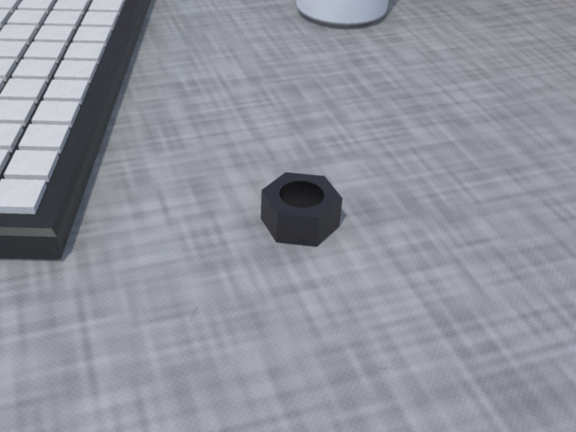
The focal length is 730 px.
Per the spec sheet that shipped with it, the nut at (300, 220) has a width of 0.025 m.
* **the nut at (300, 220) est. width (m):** 0.025
